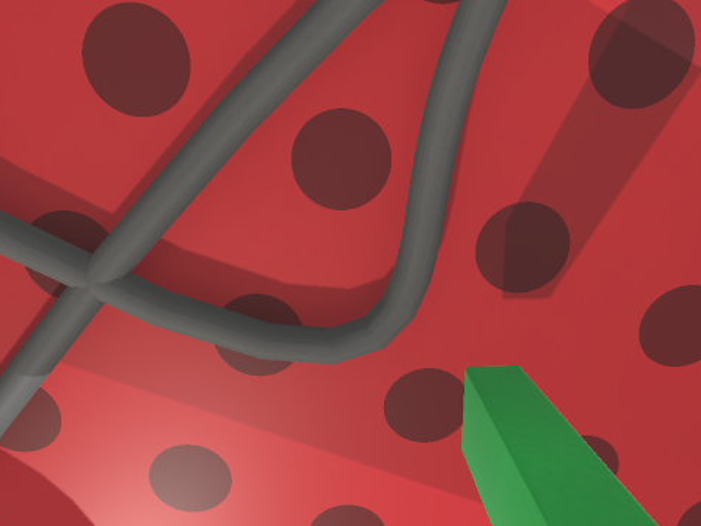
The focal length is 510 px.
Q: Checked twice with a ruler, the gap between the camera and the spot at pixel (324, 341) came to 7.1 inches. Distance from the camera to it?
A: 7.1 inches
